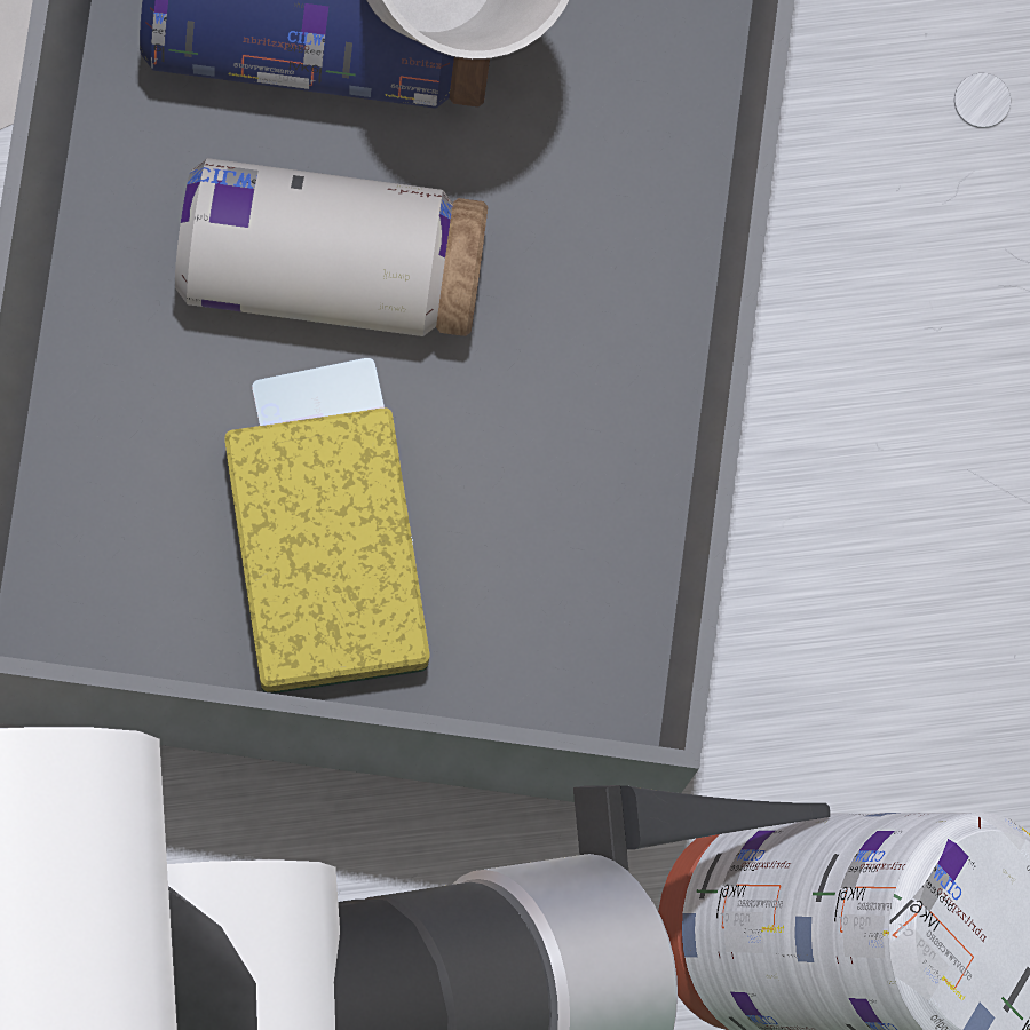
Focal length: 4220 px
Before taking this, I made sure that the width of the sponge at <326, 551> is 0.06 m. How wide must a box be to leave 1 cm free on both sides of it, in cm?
It works out to 8 cm.
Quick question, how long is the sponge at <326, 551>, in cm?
It's 9 cm long.
